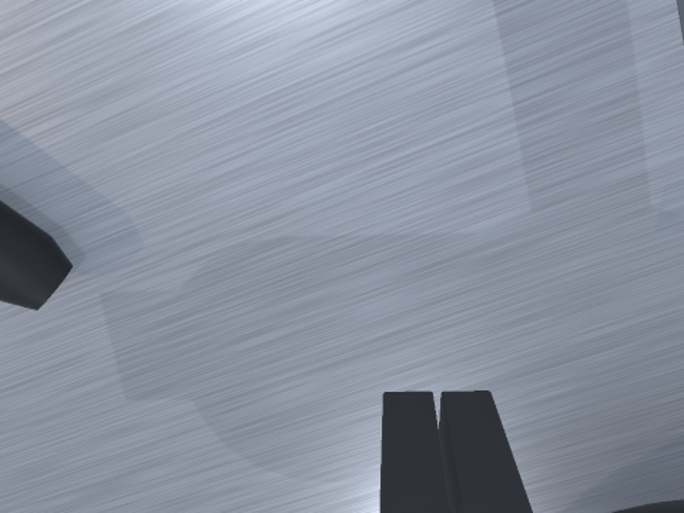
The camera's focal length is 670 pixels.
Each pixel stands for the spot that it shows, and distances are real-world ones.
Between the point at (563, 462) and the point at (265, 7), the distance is 11.7 centimeters.
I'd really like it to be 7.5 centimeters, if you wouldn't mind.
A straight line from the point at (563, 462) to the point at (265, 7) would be 11.7 centimeters long.
